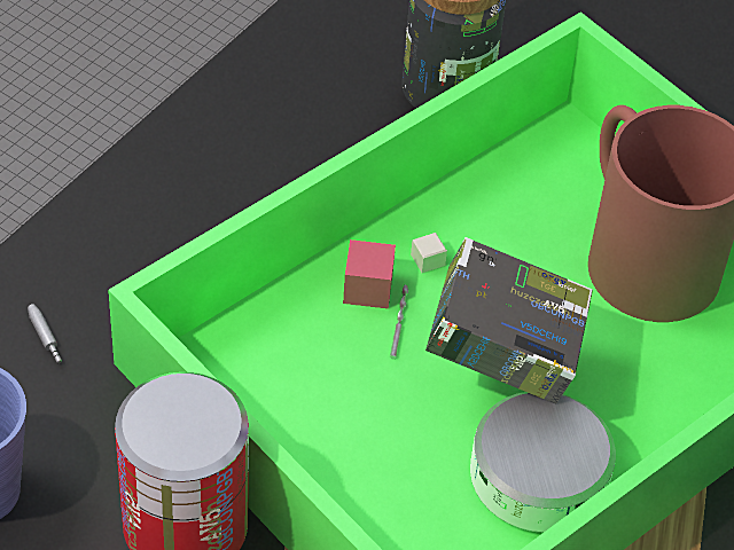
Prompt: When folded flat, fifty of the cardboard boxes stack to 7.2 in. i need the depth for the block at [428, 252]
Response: 51.6 in.

